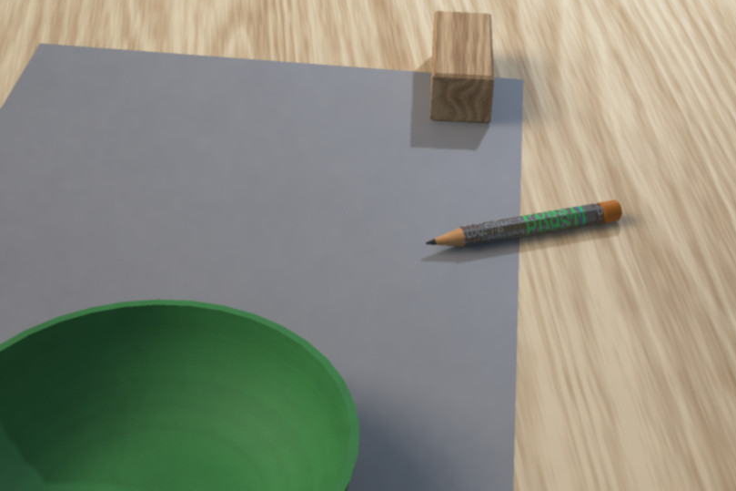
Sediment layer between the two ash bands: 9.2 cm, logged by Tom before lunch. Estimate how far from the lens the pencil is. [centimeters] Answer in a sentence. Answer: In camera coordinates, the pencil has a depth of 62.9 cm.
